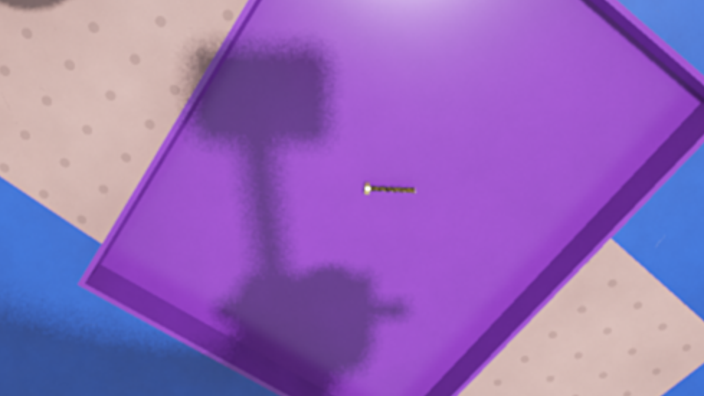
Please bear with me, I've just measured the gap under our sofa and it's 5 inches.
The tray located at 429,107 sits 13 inches from the camera.
